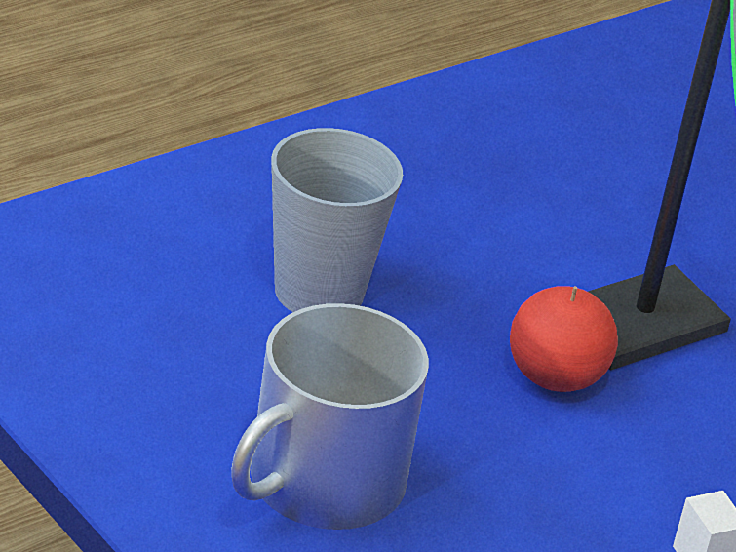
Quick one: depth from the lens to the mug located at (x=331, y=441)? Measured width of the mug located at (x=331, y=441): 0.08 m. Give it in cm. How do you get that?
True size = 8.0 cm (from the question)
Edges: (261, 394), (414, 439)
Apparent size = √((414 − 261)² + (439 − 394)²) = 159 px
Focal length ≈ 2520 px
Distance = focal length × true size ÷ apparent size = 2520 × 8.0 ÷ 159 = 126.8 cm
